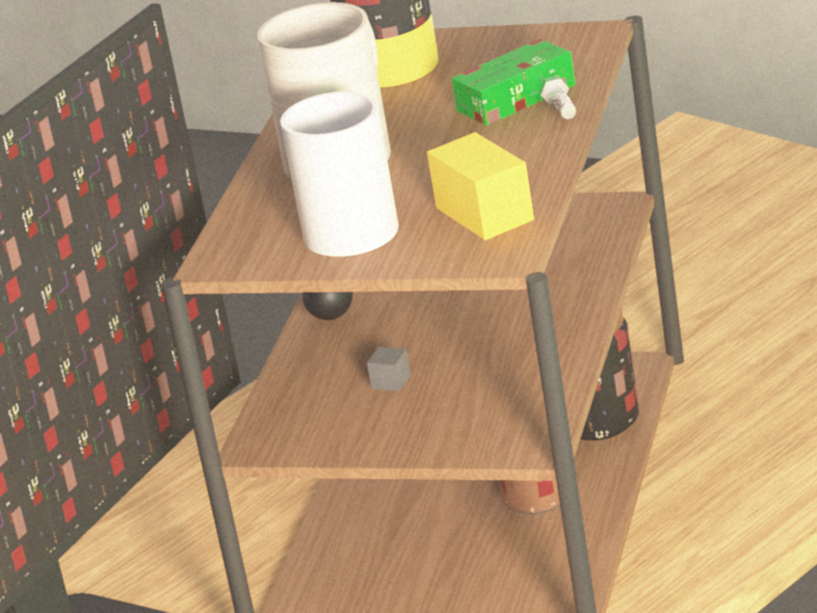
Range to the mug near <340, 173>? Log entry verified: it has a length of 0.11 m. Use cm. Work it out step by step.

Actual size: about 11.0 cm (your figure)
Edge pixels: (325, 93), (354, 253)
Size in the image = sqrt((354 - 325)^2 + (253 - 93)^2) = 163 px
Focal length: about 2690 px
Distance from the camera = focal length * actual size / size in the image = 2690 * 11.0 / 163 = 181.5 cm
